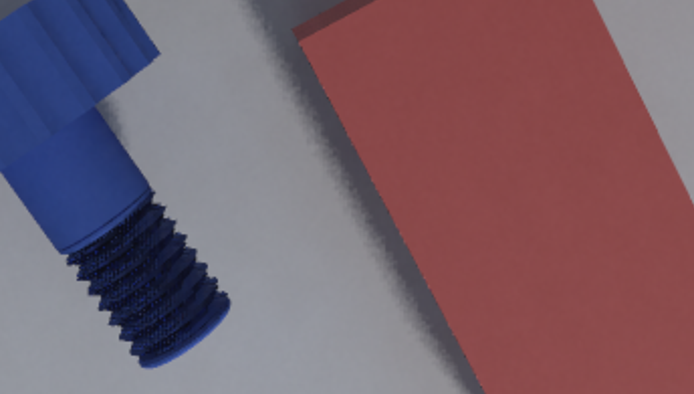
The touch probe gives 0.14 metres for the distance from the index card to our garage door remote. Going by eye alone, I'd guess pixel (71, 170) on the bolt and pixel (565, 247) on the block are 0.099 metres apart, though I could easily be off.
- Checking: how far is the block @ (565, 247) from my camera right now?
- 0.202 metres
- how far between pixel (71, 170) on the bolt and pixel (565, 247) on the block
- 0.084 metres
